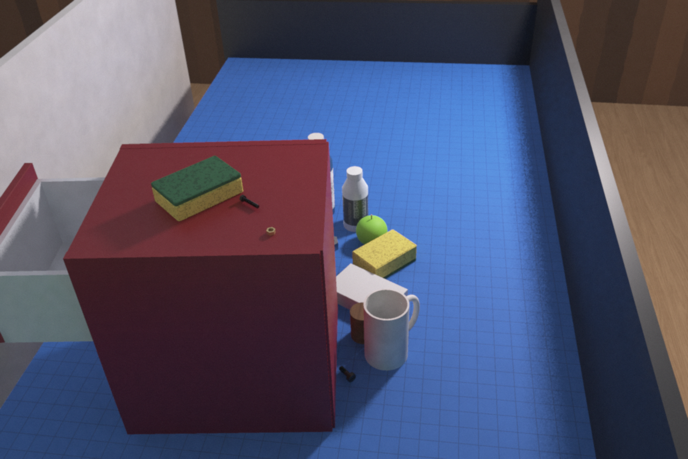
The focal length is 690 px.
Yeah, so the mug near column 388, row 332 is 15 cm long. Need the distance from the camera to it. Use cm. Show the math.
Real size ≈ 15.0 cm (your figure)
Endpoints: (391, 289), (391, 370)
Size in pixels = 370 − 289 = 81 px
Distance = focal length × real size ÷ size in pixels = 690 × 15.0 ÷ 81 = 127.8 cm
